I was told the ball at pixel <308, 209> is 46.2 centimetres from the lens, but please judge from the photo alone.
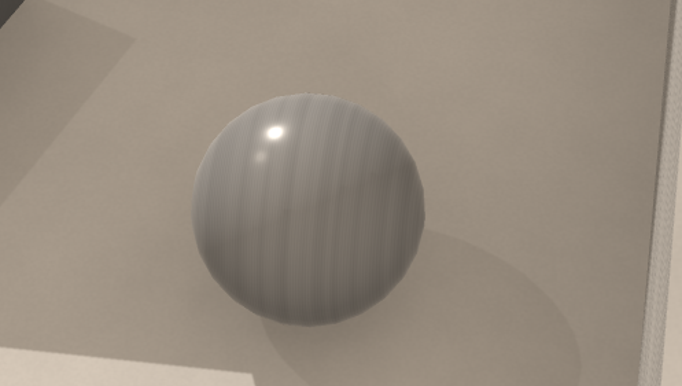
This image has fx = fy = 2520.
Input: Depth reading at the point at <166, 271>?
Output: 44.7 centimetres
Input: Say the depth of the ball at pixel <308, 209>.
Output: 41 centimetres
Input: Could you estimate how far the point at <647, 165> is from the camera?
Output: 45.9 centimetres
